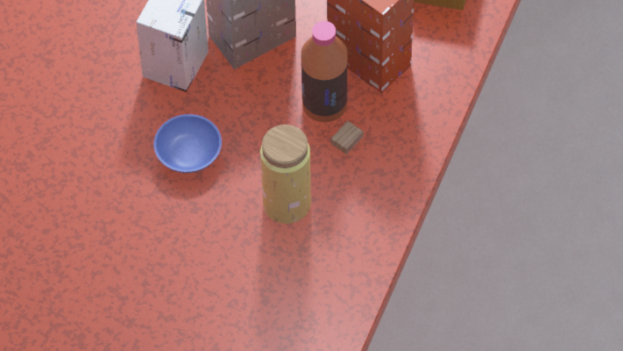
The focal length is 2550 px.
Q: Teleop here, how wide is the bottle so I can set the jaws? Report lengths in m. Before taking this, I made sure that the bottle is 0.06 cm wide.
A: About 0.06 m, going by the photo. Is 0.06 cm a typo?
